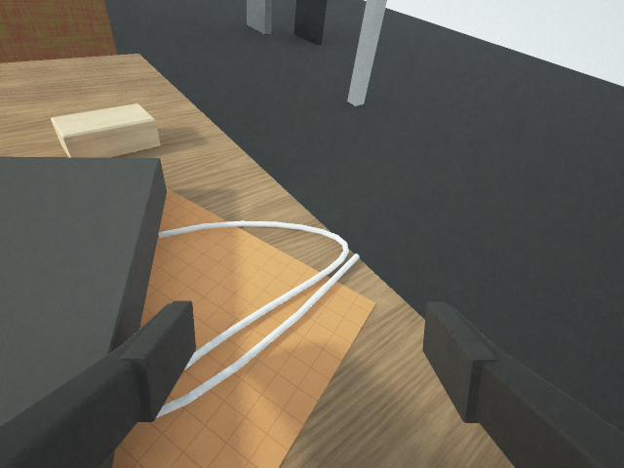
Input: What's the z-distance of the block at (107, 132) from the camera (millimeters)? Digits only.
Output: 247
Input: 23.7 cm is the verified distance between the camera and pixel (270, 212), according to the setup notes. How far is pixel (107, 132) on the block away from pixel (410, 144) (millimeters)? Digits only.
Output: 1714
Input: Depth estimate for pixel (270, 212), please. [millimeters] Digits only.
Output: 237
